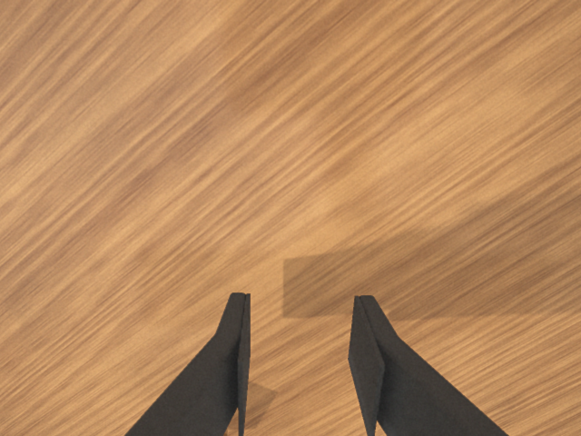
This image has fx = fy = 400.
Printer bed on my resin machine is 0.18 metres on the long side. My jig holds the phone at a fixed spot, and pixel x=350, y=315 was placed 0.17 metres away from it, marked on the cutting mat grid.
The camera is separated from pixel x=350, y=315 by 0.17 metres.
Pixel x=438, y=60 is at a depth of 0.13 metres.
